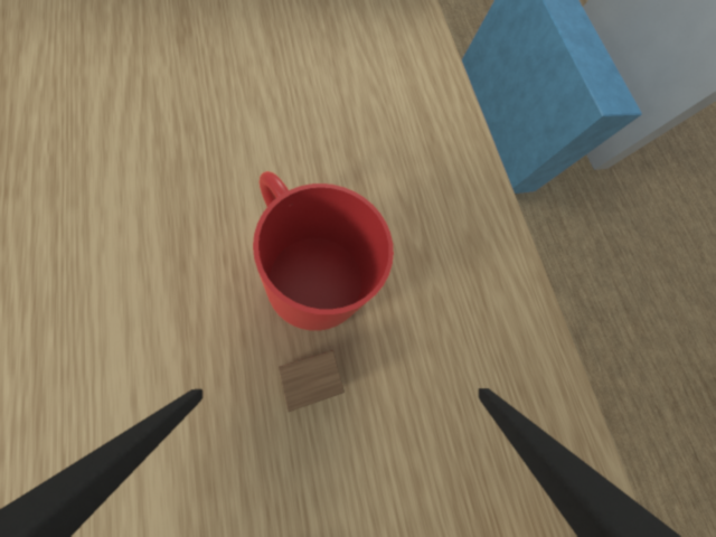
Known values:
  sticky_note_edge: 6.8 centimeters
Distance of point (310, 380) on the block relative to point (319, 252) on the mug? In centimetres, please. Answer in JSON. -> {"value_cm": 11}
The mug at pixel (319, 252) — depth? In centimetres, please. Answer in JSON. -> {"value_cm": 27.1}
